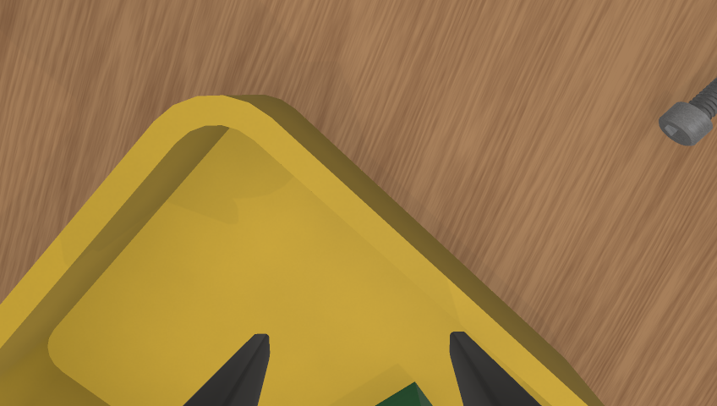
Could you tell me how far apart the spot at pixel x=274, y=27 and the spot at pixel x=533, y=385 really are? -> 146 millimetres
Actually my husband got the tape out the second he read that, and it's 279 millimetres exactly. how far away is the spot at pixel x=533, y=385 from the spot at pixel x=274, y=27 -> 279 millimetres
